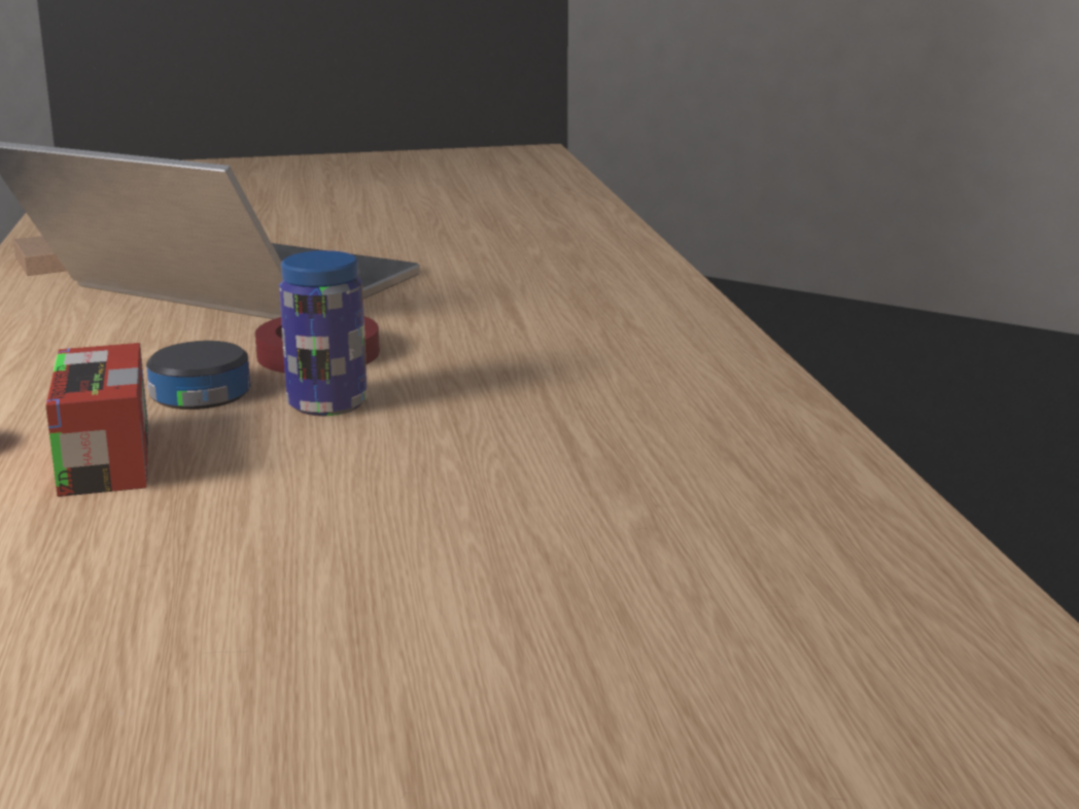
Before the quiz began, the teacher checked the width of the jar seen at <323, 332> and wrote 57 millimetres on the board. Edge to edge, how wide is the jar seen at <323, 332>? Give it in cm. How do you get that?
Physical size = 5.7 cm (from the question)
So the width is 5.7 cm.
